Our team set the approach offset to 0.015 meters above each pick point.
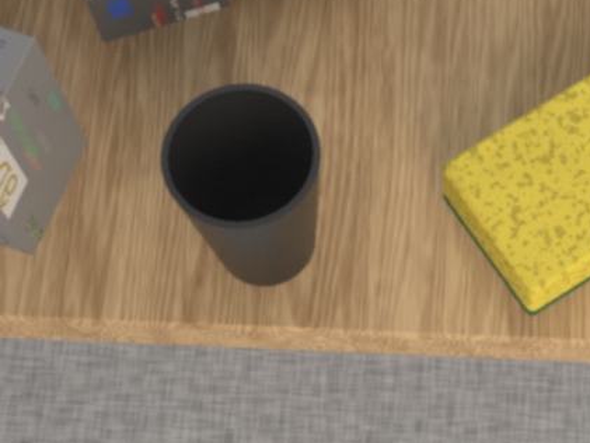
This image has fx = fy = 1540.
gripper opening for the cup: 0.063 meters
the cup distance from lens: 0.702 meters
